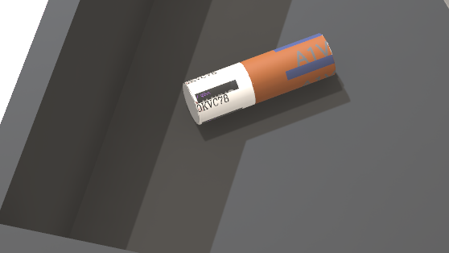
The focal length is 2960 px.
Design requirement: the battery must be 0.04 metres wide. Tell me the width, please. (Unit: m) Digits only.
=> 0.02
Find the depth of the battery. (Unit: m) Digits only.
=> 1.39
